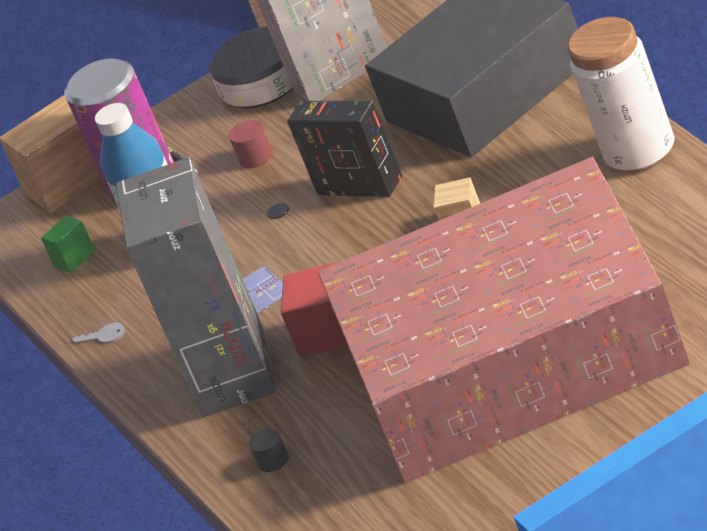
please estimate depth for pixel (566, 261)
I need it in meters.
3.35 m.
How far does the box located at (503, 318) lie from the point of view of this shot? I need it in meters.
3.32 m.
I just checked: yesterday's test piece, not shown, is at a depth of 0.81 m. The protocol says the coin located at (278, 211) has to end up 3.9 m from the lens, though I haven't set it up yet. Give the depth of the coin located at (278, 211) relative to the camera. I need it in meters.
3.68 m.
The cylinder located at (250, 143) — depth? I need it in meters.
3.74 m.
